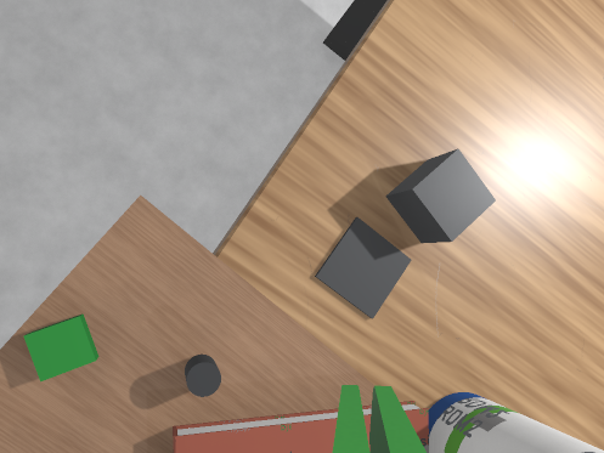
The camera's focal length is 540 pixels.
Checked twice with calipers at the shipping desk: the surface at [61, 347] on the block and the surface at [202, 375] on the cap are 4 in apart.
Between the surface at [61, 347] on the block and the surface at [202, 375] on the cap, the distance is 4 in.
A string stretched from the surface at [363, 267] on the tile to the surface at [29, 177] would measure 46 in.
